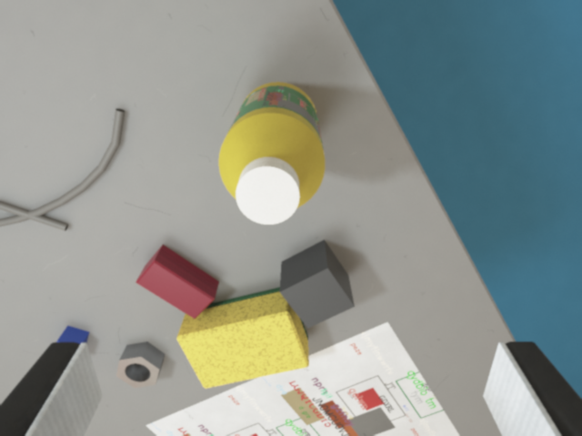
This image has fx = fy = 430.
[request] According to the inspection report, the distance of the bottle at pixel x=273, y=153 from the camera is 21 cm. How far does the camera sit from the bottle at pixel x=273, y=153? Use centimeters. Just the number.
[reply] 21
